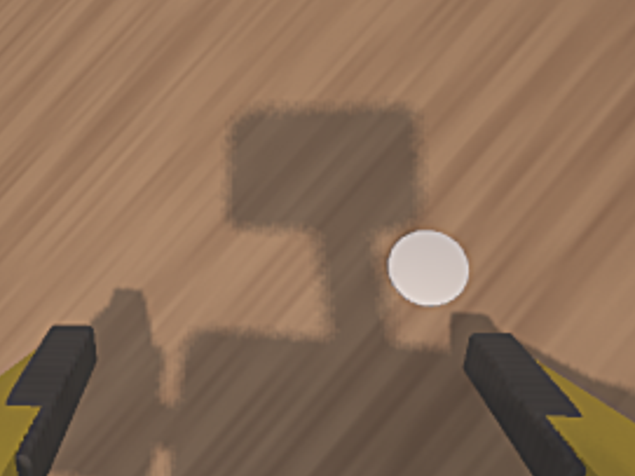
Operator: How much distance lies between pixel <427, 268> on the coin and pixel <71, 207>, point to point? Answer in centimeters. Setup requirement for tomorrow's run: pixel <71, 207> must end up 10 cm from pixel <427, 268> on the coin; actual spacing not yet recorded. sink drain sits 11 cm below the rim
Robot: 10.6
